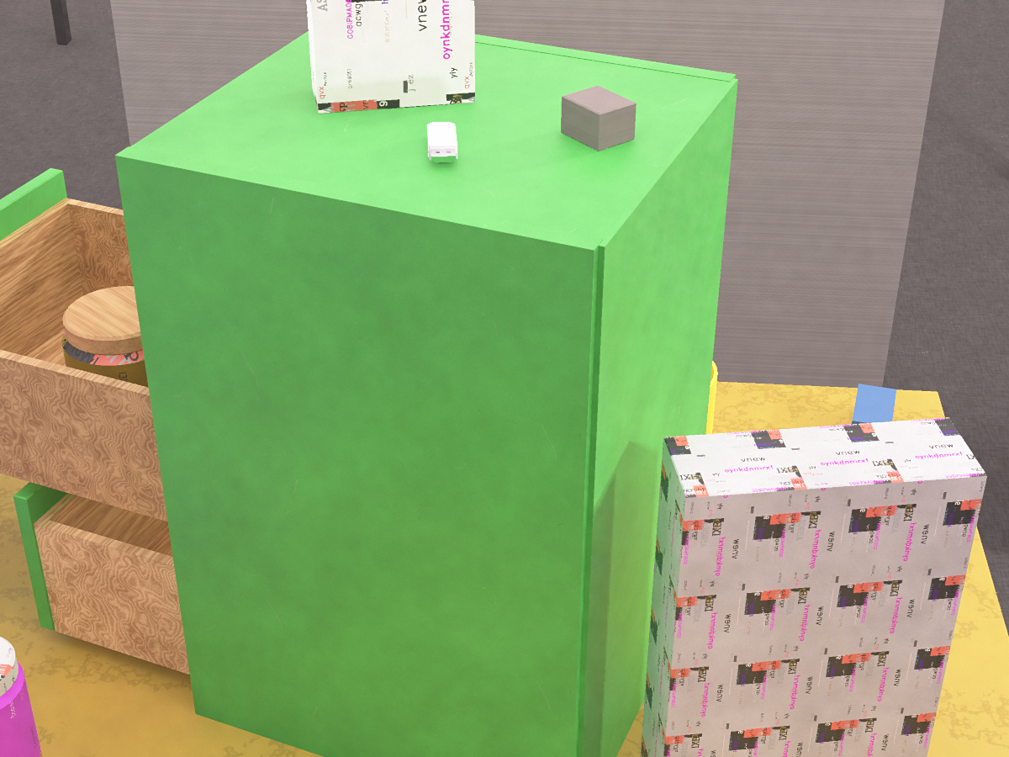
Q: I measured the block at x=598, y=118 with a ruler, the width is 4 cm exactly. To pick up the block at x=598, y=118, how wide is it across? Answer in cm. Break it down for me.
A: True span ≈ 4.0 cm (given)
So the width is 4.0 cm.
